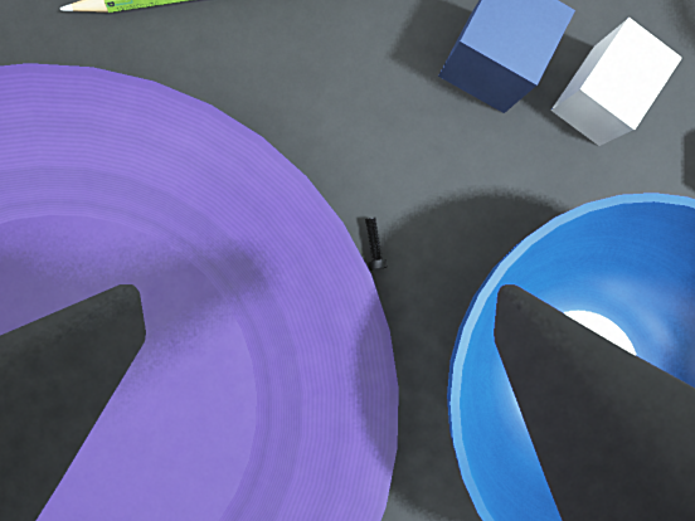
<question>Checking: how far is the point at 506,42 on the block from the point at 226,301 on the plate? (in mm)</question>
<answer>149</answer>
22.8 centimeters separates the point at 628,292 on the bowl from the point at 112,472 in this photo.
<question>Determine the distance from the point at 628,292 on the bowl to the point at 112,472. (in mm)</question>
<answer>228</answer>
